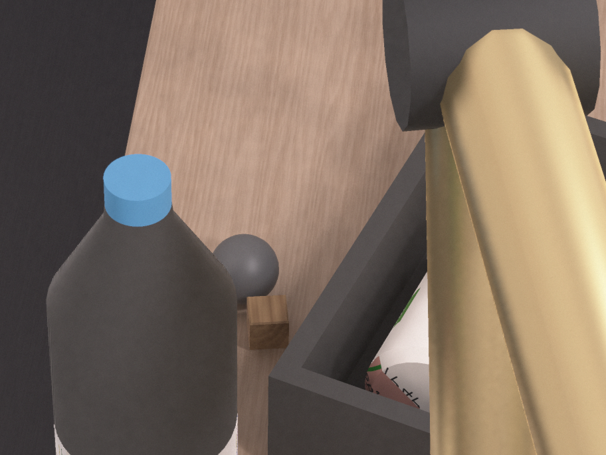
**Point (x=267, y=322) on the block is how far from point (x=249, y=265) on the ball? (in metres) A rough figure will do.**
0.04

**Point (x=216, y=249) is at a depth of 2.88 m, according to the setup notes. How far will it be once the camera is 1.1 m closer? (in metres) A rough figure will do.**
1.78

